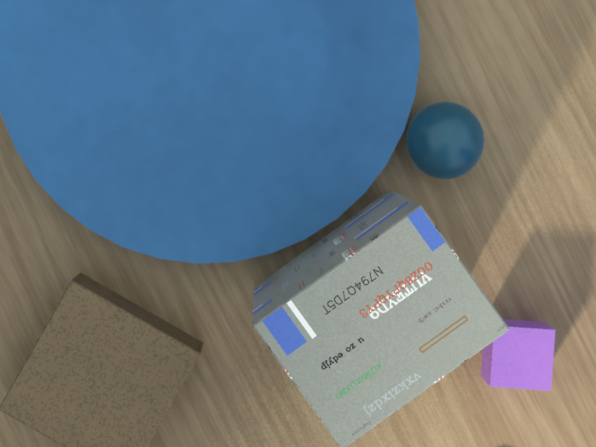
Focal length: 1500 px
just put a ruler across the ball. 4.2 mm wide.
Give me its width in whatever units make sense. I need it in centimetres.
I think there's been a mix-up: it looks like 4.2 cm, not 4.2 mm.
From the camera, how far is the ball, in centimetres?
Roughly 80.2 cm.
